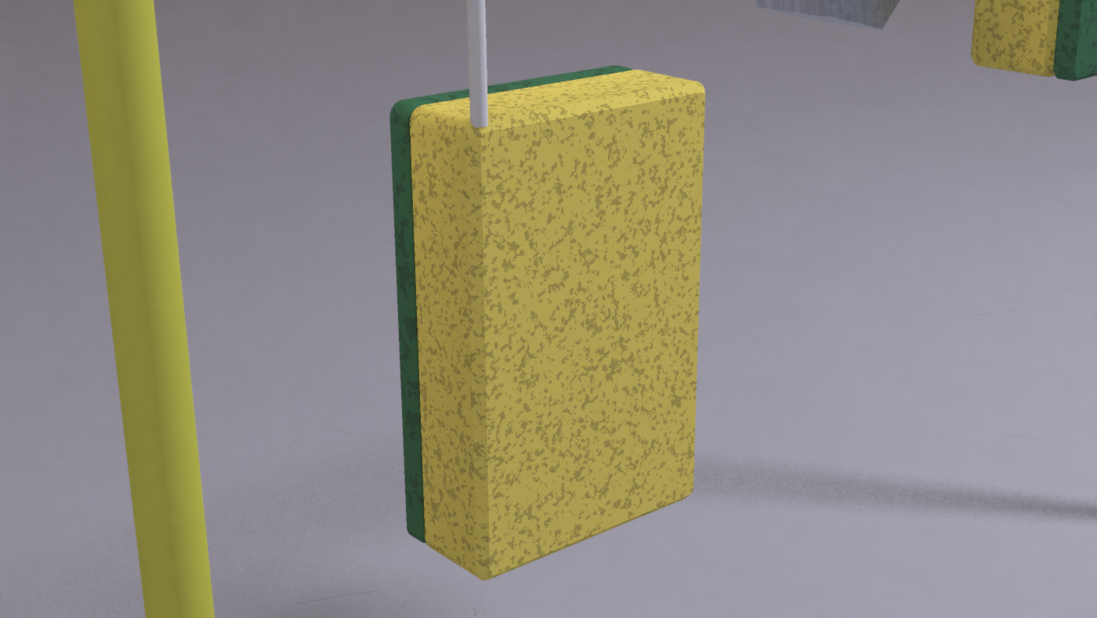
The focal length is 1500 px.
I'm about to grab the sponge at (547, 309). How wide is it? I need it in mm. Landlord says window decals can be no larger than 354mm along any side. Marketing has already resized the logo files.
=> 67mm
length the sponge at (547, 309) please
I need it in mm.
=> 101mm
